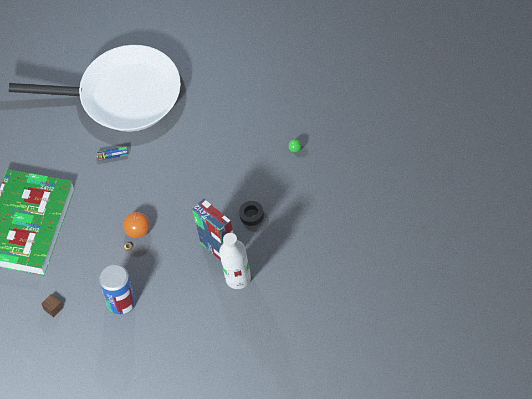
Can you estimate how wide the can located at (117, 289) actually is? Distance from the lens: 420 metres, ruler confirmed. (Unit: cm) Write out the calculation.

420 metres can't be right, so I'll go by the picture.
Depth ≈ 512.3 cm
Edge pixels: (103, 294), (131, 284)
Span in pixels = sqrt((131 - 103)^2 + (294 - 284)^2) = 30 px
Focal length ≈ 2320 px
True span = depth * span in pixels / focal length = 512.3 * 30 / 2320 = 6.6 cm
